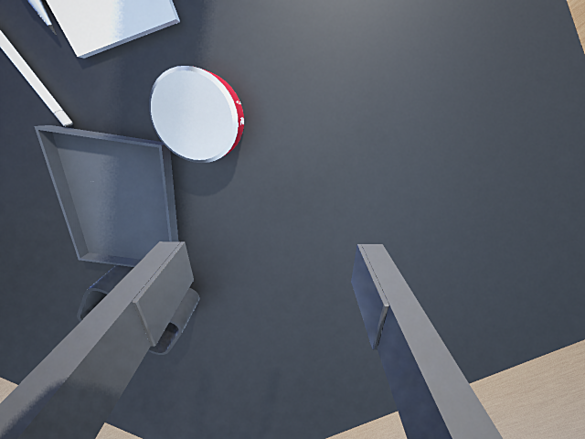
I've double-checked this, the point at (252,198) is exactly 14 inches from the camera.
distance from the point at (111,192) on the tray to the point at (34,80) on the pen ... 6 inches
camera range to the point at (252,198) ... 14 inches
